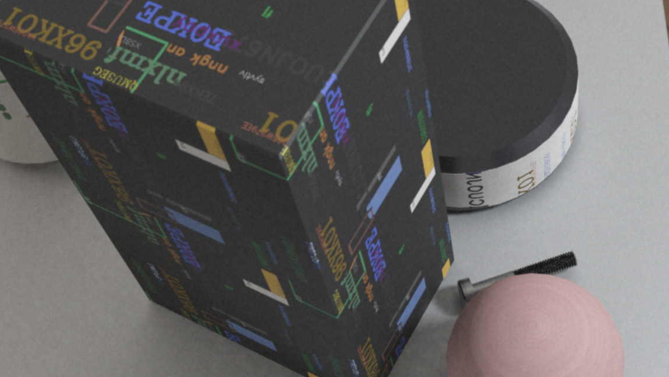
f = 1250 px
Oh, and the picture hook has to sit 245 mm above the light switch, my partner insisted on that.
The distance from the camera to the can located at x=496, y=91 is 448 mm.
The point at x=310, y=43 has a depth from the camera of 307 mm.
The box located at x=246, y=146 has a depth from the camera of 296 mm.
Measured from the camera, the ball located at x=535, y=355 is 374 mm away.
